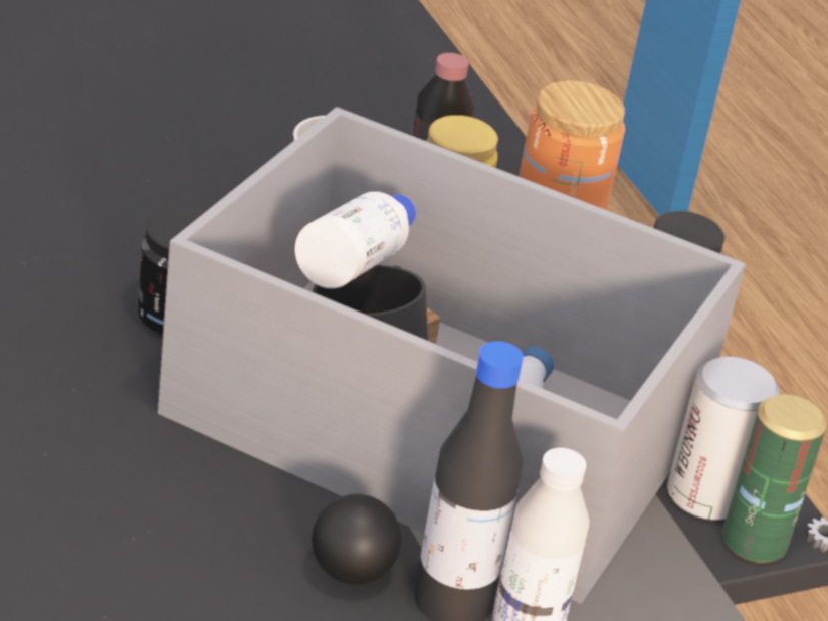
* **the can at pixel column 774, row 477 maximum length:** 0.14 m
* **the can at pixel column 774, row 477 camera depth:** 1.52 m
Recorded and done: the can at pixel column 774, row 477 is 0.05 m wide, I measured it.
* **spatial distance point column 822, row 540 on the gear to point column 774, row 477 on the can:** 0.1 m
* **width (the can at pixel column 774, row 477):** 0.05 m
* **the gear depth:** 1.54 m
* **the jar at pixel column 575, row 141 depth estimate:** 1.76 m
